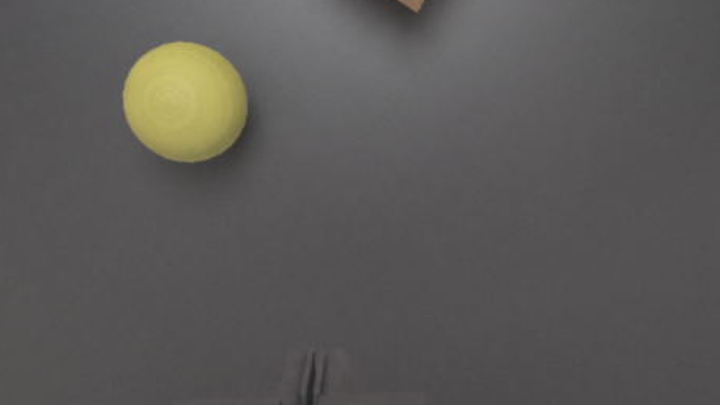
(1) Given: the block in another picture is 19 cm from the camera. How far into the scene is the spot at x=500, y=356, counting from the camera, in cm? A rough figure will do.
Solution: I'd estimate 26 cm.
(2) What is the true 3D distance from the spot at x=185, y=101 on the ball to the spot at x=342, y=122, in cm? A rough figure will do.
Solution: 7 cm
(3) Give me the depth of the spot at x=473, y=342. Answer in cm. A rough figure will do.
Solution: Depth: 25 cm.
